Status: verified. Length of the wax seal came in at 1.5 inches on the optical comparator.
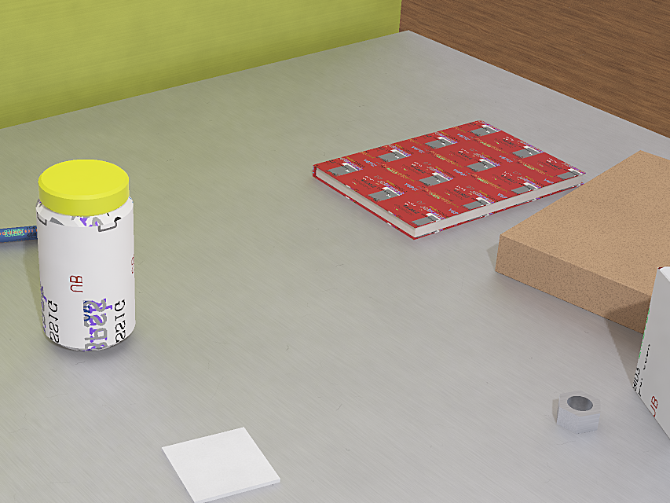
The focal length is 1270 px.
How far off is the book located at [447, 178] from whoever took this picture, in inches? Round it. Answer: 43 inches.
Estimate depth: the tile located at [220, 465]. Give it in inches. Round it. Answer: 30 inches.
